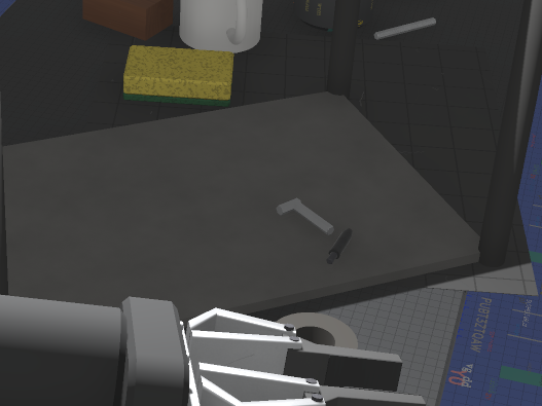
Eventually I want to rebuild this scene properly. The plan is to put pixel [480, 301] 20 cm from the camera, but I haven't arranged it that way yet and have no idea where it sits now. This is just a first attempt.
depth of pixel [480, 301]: 234.5 cm
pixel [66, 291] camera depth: 103.8 cm
